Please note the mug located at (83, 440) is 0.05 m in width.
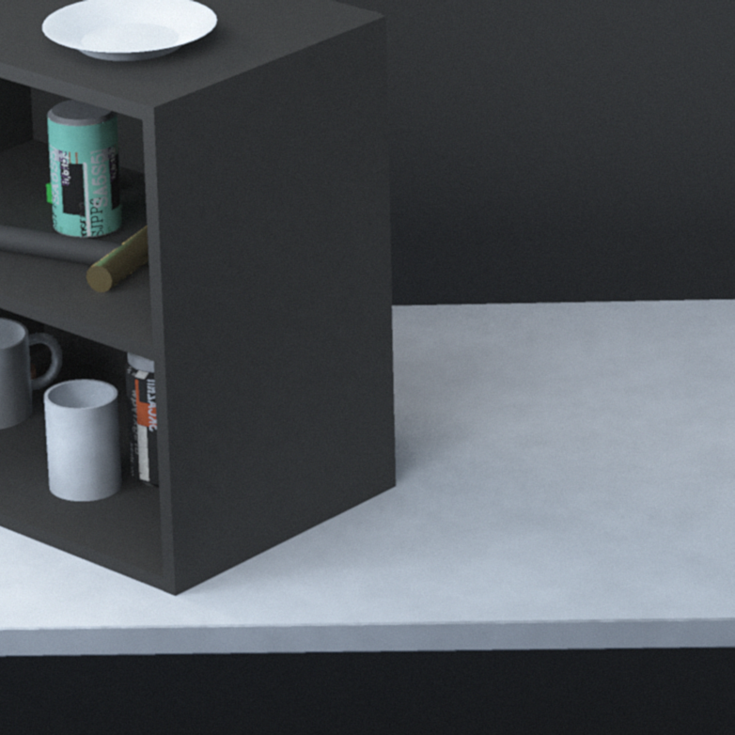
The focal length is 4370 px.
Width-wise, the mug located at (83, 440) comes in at 0.05 m.
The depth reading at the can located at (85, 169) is 3.04 m.
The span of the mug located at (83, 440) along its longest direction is 0.09 m.
